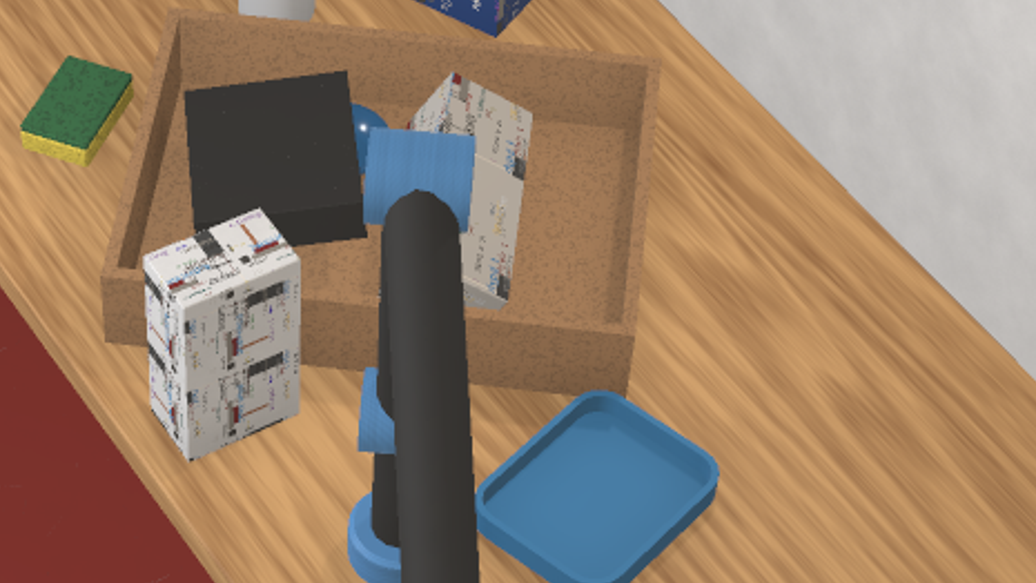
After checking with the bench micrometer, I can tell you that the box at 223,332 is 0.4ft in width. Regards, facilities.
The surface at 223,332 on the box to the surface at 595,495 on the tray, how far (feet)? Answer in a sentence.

As the crow flies, the surface at 223,332 on the box to the surface at 595,495 on the tray is 1.1ft.

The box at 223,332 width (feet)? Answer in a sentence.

In reality, the box at 223,332 is 0.4ft wide.

